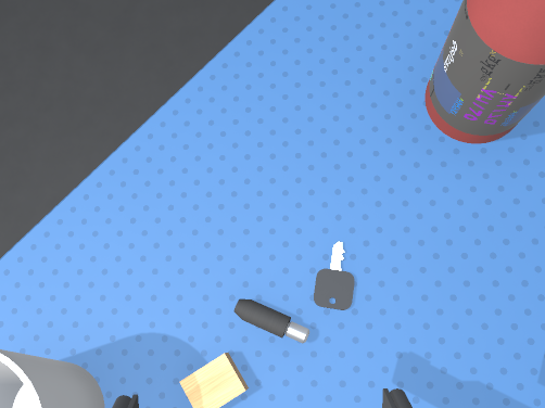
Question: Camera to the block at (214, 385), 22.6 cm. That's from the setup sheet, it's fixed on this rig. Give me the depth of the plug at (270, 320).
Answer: The depth is 23 cm.

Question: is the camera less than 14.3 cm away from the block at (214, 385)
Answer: no

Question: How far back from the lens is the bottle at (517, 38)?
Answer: It's 16.8 cm away.

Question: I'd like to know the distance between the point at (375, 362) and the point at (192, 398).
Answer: It comes to 8.1 cm.

